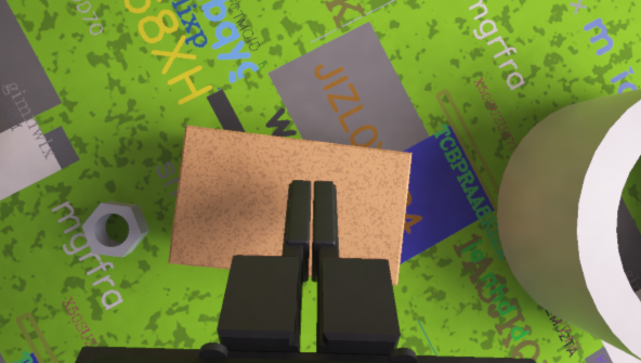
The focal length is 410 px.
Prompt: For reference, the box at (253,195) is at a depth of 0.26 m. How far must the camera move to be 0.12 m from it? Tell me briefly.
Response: That comes to 0.14 m.

